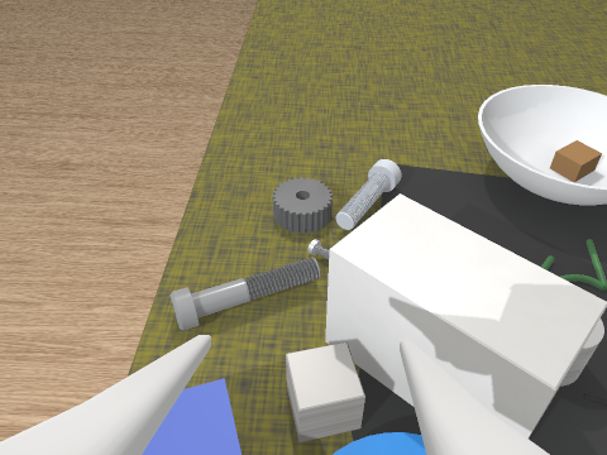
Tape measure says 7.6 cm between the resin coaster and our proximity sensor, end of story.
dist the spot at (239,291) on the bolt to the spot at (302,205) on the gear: 9.2 cm
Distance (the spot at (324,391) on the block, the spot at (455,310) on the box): 7.8 cm
